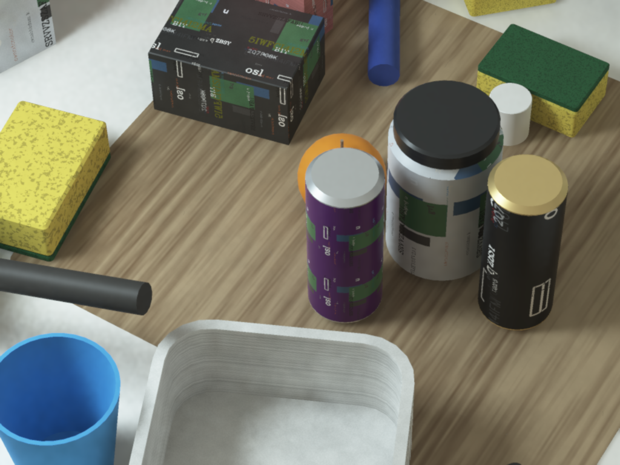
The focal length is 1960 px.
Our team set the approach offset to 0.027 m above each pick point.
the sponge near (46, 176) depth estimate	1.4 m.
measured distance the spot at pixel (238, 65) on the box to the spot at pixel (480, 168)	0.2 m.
